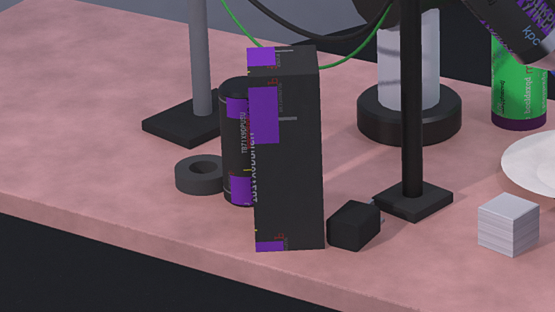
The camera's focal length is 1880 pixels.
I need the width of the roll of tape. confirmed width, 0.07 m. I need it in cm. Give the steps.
Physical size = 7.0 cm (from the question)
No estimate is needed, so the answer is 7.0 cm.
